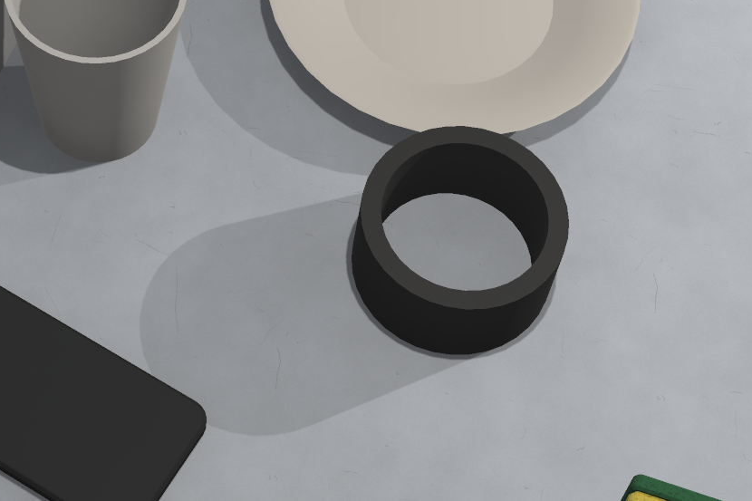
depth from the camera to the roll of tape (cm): 102
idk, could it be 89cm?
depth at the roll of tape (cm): 102
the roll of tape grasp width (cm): 9
